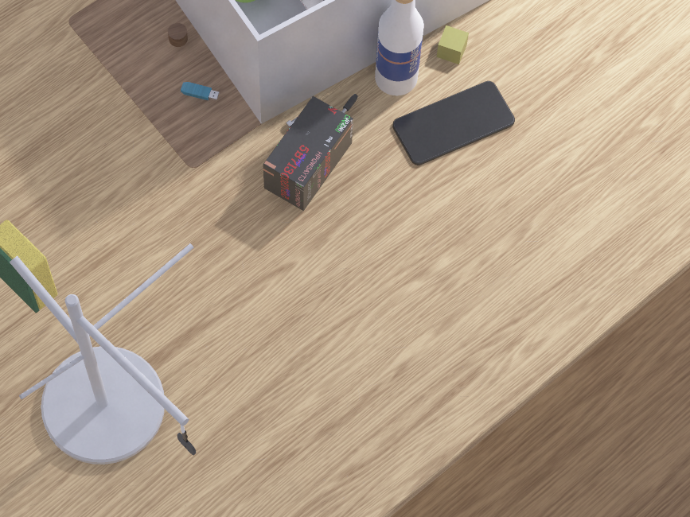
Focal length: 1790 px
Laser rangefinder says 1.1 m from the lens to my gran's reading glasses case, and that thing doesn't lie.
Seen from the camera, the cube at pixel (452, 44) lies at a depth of 2.5 m.
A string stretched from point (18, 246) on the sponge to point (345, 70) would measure 0.6 m.
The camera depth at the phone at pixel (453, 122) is 2.5 m.
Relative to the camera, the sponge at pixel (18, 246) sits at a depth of 2.1 m.
